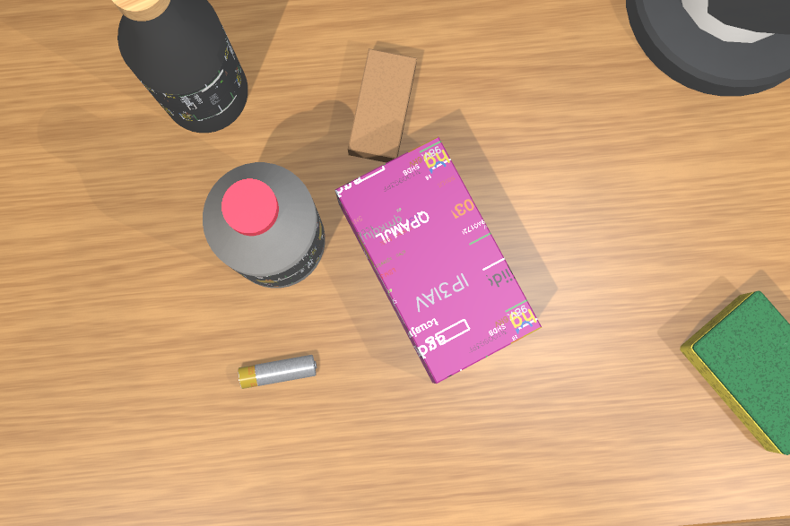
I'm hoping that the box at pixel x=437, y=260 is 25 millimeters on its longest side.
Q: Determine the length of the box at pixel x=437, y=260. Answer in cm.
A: 13.5 centimeters
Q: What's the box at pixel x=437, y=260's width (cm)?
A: 7.6 centimeters
